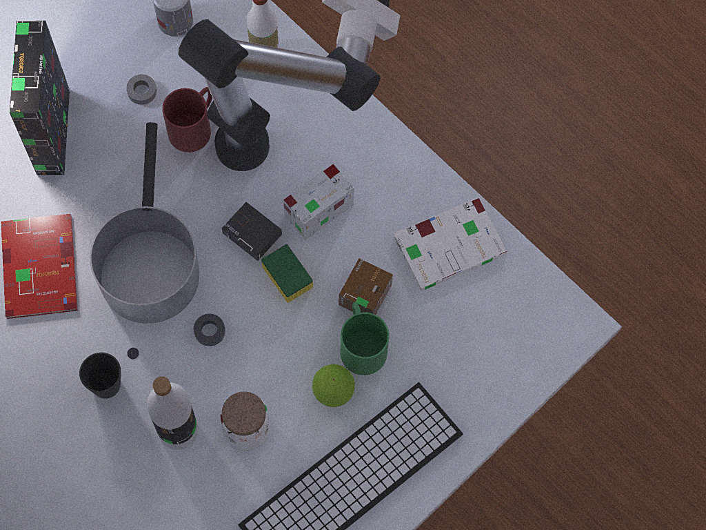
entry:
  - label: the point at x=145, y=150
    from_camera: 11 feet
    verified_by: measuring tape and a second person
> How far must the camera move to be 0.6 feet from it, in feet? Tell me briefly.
It works out to 10.4 feet.
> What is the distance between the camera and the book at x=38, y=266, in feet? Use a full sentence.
The distance from the camera to the book at x=38, y=266 is 11.1 feet.
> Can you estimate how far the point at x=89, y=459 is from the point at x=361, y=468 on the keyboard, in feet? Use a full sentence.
Between the point at x=361, y=468 on the keyboard and the point at x=89, y=459, the distance is 1.9 feet.
